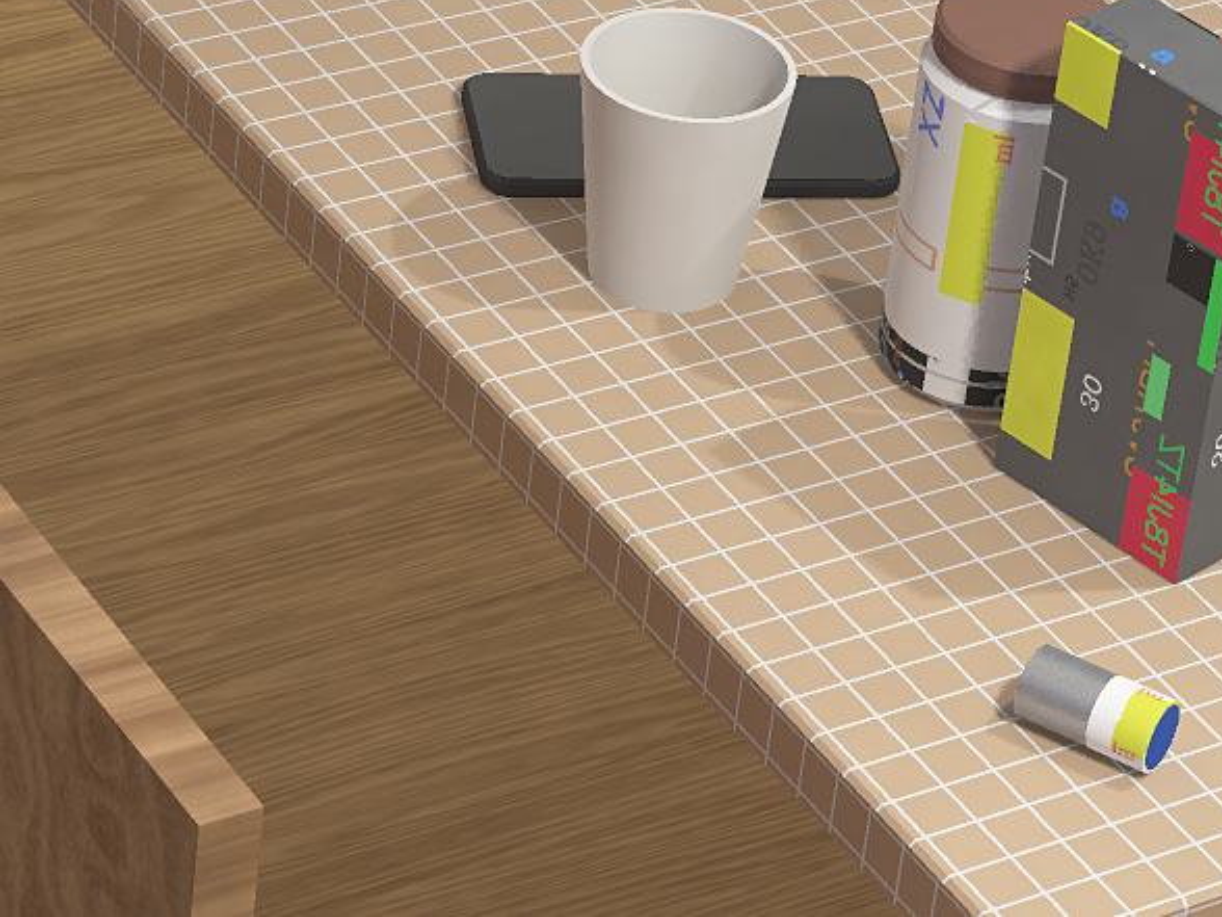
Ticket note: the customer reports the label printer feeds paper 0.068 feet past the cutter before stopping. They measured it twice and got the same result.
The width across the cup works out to 0.2 feet.
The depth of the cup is 7.2 feet.
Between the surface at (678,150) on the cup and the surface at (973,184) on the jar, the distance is 0.4 feet.
